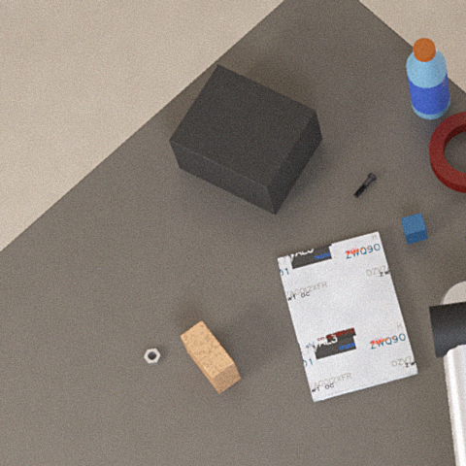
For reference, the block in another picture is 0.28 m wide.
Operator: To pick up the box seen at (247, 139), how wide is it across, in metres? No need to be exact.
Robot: 0.2
